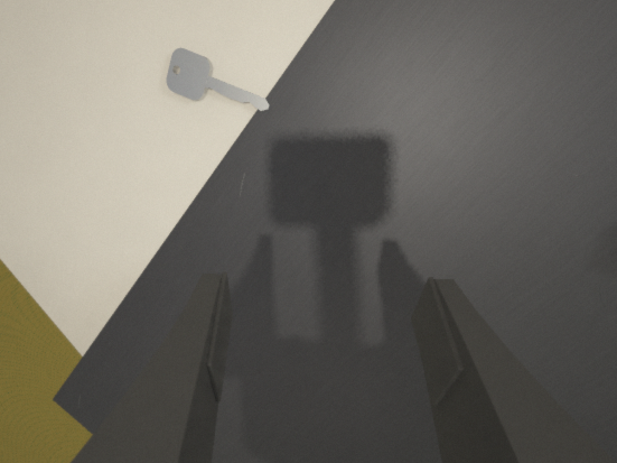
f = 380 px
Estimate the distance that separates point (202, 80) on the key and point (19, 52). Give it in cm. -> 10.9cm.
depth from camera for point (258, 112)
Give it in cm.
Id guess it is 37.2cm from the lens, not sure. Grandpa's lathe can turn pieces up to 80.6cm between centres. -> 18.4cm.
